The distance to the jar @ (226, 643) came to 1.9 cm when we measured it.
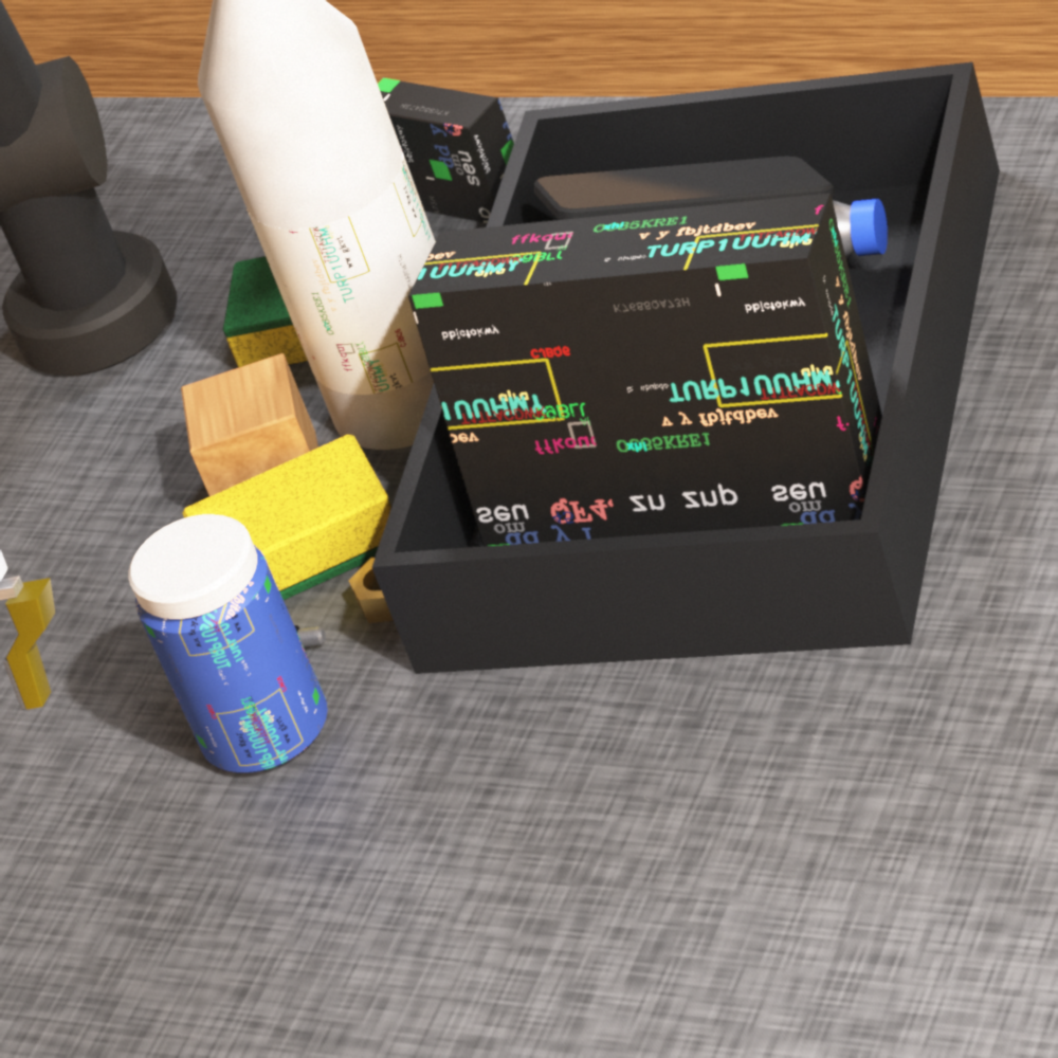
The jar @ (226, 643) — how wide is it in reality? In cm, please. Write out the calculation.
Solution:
1.9 cm can't be right, so I'll go by the picture.
Depth ≈ 191.1 cm
Opposite edges: (164, 671), (289, 616)
Apparent size = √((289 − 164)² + (671 − 616)²) = 137 px
Focal length ≈ 3860 px
Real size = depth × apparent size ÷ focal length = 191.1 × 137 ÷ 3860 = 6.8 cm
